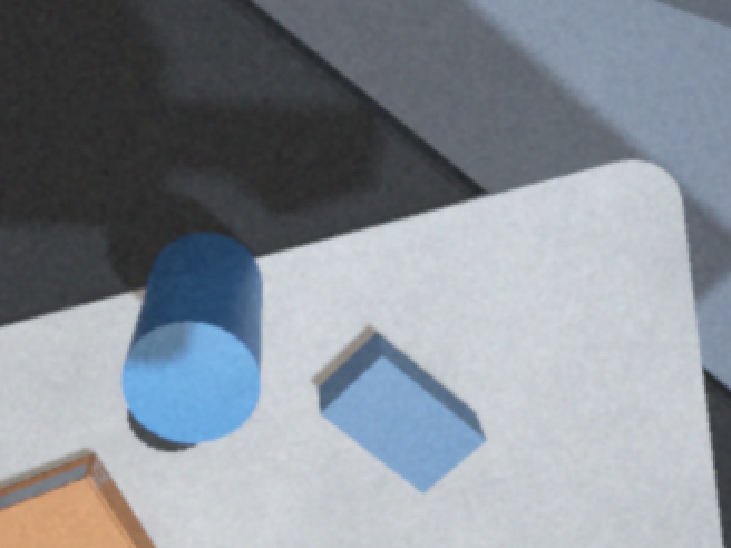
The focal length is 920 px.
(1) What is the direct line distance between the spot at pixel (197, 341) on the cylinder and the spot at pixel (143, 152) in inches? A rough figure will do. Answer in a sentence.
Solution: From the spot at pixel (197, 341) on the cylinder to the spot at pixel (143, 152) it is 3 inches.
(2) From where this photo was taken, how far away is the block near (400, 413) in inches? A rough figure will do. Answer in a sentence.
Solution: The block near (400, 413) is at a depth of 11 inches.
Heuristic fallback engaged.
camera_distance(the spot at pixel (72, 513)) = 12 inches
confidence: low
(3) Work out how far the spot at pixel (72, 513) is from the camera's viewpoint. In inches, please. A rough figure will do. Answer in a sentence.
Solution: The depth of the spot at pixel (72, 513) is 11 inches.
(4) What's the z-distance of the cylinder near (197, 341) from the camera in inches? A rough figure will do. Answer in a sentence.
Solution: Along the camera's viewing axis, the cylinder near (197, 341) is 8 inches out.
